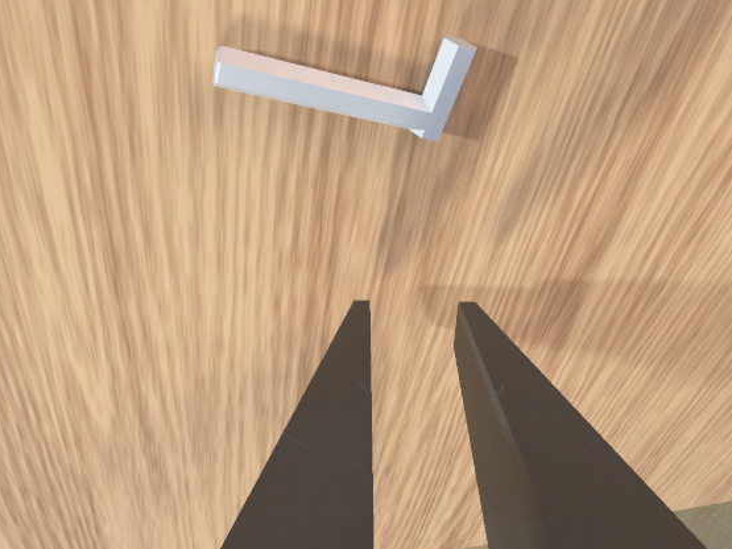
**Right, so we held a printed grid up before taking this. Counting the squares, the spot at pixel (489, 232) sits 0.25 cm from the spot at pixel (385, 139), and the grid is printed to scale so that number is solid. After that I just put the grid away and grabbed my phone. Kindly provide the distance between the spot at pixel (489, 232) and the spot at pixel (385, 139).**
That 0.25 cm doesn't fit this picture. I'd estimate 3.3 cm.

